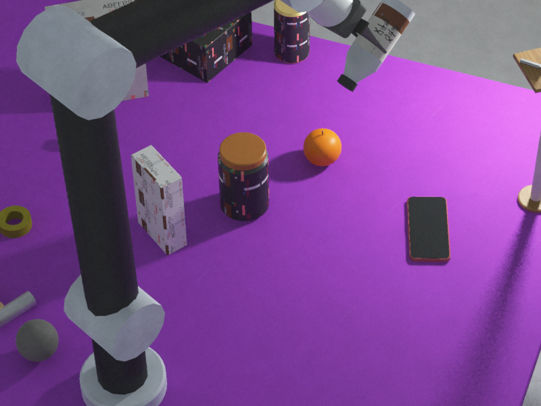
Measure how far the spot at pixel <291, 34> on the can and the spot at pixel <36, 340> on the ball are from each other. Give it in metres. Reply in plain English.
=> Roughly 0.79 m.
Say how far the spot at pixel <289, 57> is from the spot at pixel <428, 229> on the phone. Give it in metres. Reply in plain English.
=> Roughly 0.48 m.
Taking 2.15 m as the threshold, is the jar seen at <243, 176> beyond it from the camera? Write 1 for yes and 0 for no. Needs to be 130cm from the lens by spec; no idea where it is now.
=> 1
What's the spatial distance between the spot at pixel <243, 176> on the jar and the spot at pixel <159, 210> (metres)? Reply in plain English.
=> About 0.15 m apart.
